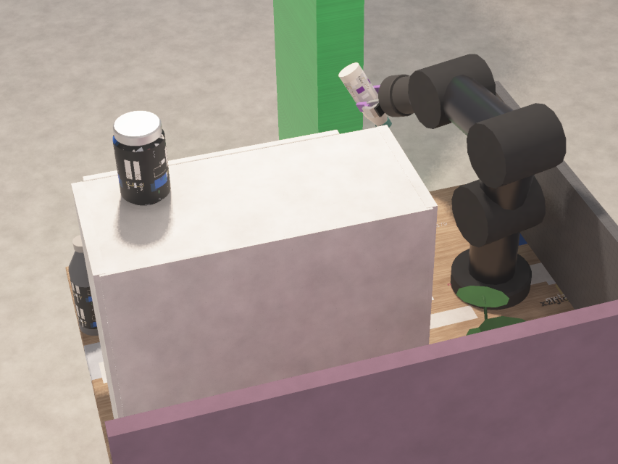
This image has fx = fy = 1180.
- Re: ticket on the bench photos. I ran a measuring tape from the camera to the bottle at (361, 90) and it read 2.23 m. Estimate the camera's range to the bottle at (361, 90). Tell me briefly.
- Depth: 2.23 m.
